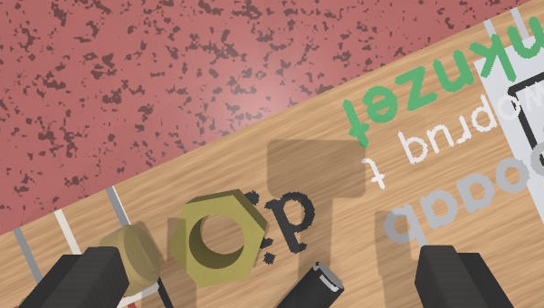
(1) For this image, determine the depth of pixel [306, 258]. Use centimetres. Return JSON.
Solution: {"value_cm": 18}
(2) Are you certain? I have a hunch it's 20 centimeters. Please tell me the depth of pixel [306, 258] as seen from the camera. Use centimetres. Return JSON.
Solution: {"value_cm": 18}
